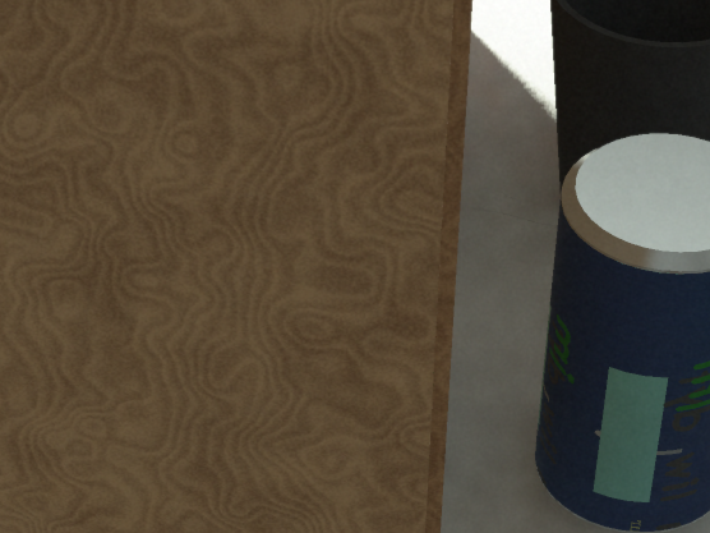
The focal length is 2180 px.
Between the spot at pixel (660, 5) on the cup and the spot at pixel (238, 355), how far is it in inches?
About 16.6 inches.
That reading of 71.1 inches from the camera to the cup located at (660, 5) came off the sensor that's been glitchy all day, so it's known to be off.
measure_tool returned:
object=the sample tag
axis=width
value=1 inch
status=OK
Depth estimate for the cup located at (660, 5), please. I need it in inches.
About 33 inches.
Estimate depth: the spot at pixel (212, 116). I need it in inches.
About 16.5 inches.
